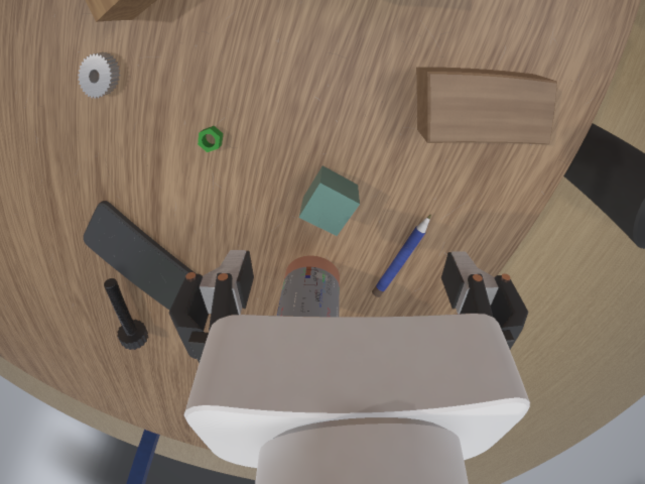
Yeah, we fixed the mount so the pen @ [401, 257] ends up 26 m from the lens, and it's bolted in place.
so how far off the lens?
That 26 m doesn't fit this picture. I'd estimate 26.3 centimeters.
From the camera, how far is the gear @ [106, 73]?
17.8 centimeters.
